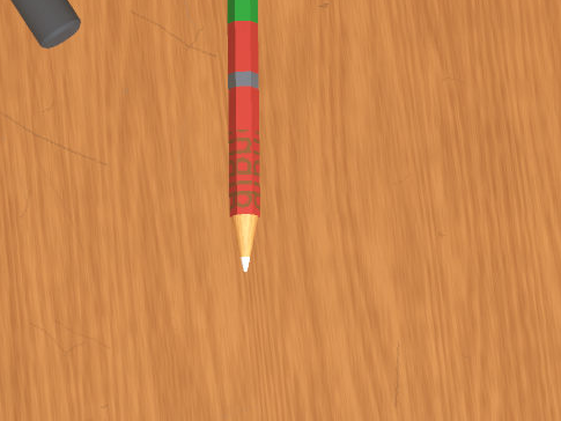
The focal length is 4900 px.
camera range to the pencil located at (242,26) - 4.4 ft.
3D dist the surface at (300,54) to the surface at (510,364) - 0.6 ft.
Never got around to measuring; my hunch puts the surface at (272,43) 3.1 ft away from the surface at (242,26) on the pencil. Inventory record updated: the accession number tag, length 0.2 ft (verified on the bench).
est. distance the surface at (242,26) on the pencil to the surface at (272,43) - 3.4 ft.
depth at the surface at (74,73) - 7.7 ft.
